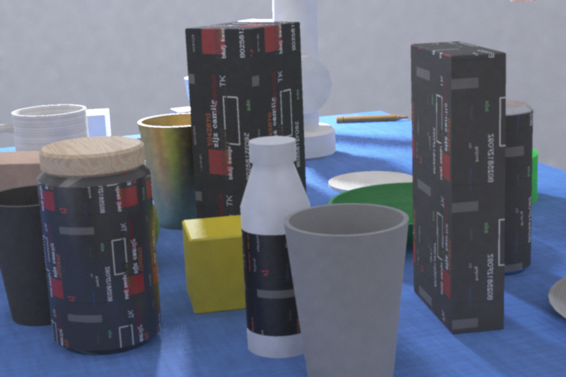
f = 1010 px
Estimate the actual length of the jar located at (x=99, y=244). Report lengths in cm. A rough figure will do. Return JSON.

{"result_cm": 15}

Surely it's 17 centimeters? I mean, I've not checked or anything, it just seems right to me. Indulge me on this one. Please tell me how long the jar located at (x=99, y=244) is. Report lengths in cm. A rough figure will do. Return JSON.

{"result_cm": 15}

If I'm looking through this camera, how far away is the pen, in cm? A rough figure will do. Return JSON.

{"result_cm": 151}

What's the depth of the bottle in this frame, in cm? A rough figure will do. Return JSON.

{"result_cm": 64}

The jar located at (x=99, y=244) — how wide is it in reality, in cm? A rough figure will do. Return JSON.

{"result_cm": 7}

